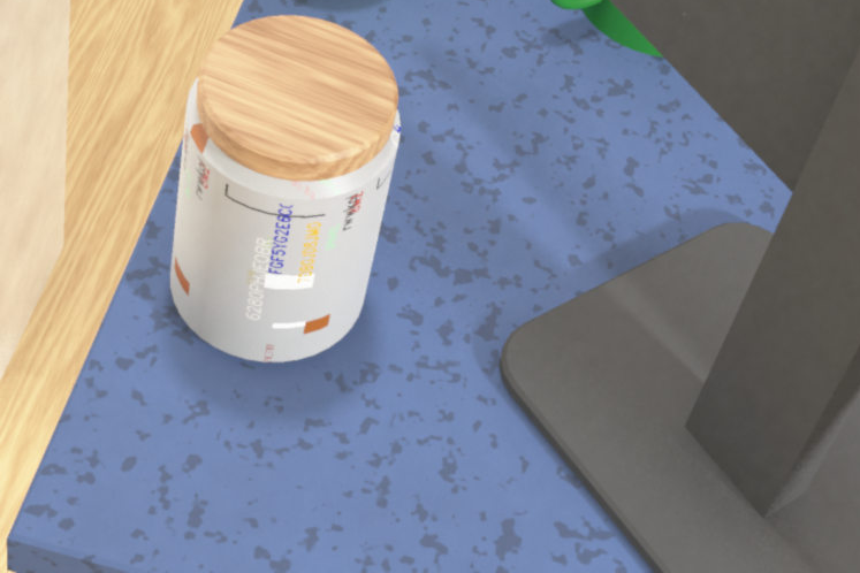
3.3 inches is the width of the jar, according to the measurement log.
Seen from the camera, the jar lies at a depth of 30.6 inches.
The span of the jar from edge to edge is 3.3 inches.
